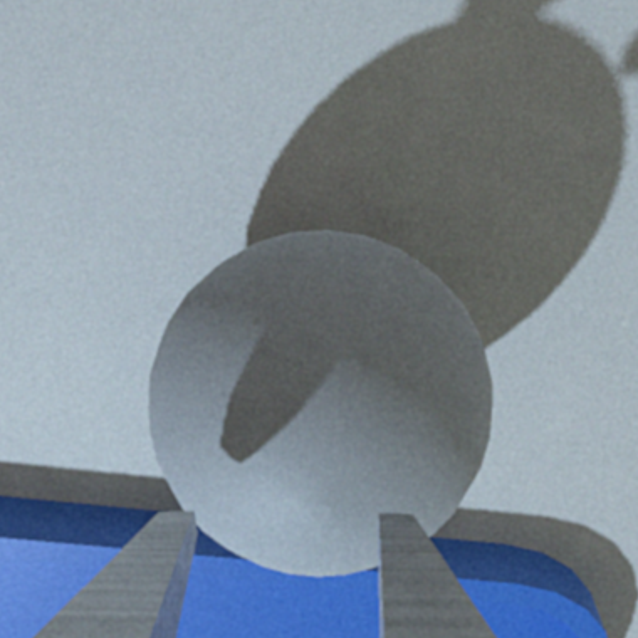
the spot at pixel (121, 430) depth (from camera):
19.9 cm
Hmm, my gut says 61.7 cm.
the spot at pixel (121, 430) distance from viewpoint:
19.9 cm
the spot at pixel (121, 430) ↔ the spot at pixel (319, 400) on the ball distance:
9.3 cm
